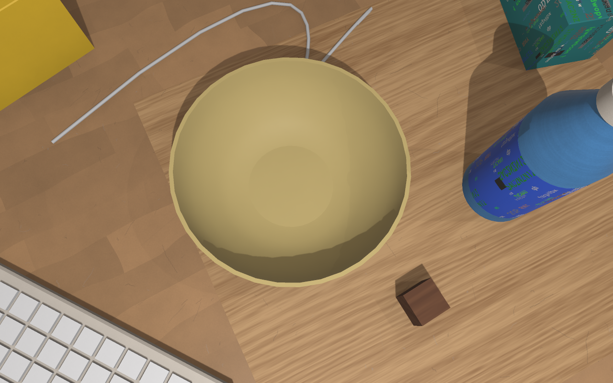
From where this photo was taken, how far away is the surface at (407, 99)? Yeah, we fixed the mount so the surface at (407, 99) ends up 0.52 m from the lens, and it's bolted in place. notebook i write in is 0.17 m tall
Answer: 0.52 m
